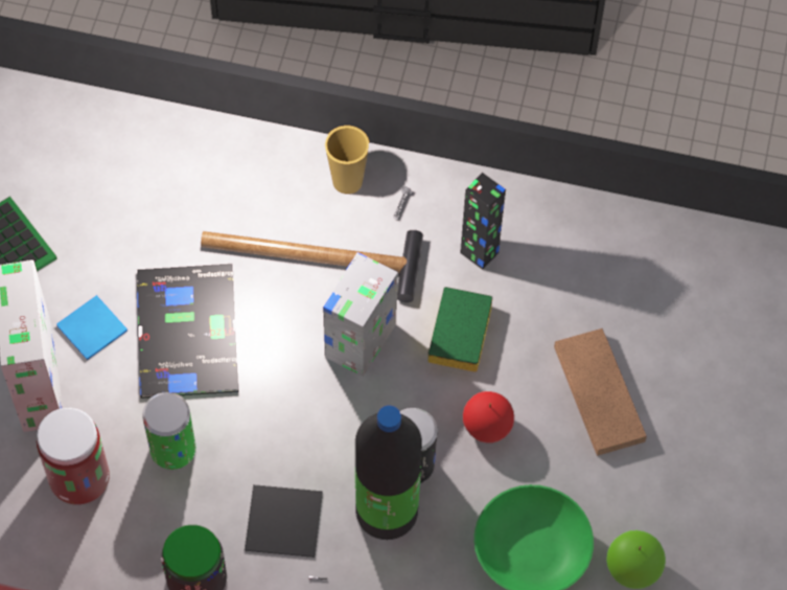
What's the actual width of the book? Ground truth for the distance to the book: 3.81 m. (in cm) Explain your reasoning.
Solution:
Depth = 381.0 cm, as given
Edge pixels: (138, 333), (235, 328)
Apparent size = sqrt((235 - 138)^2 + (333 - 328)^2) = 97 px
Focal length ≈ 2080 px
Actual size = depth * apparent size / focal length = 381.0 * 97 / 2080 = 17.8 cm
